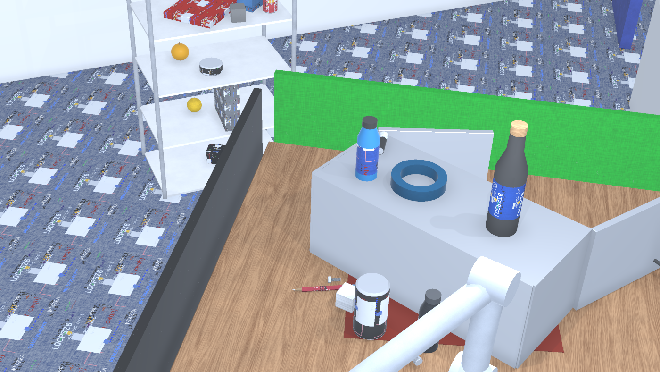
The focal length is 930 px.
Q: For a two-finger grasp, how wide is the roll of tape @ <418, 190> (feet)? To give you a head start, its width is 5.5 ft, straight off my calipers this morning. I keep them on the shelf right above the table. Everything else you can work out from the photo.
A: Roughly 0.4 ft. The 5.5 ft figure must have the wrong number or unit.
